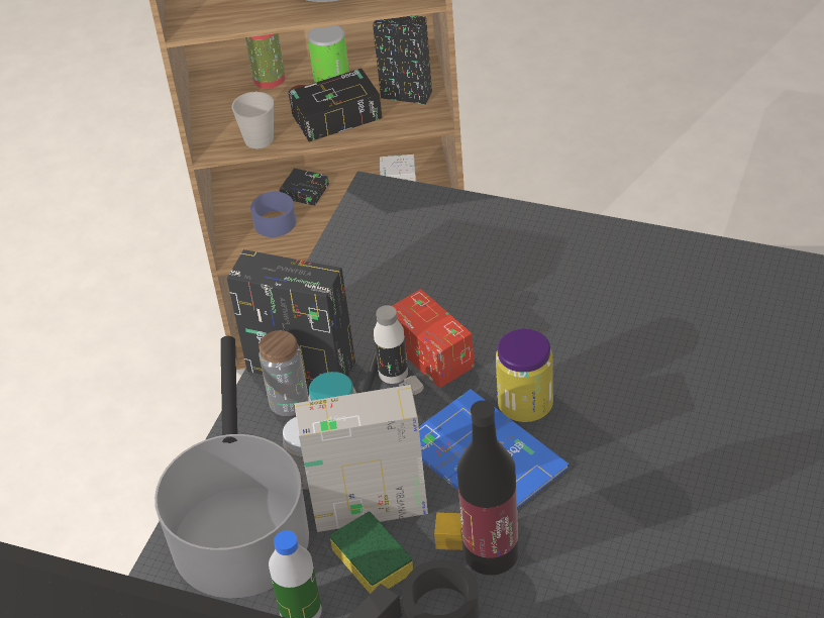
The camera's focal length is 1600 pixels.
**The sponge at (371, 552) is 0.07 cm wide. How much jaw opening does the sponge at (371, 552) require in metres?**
0.07 cm can't be right. It looks like about 0.07 m.

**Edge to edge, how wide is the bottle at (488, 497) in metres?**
Roughly 0.07 m.

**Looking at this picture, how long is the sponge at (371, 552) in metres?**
Roughly 0.11 m.

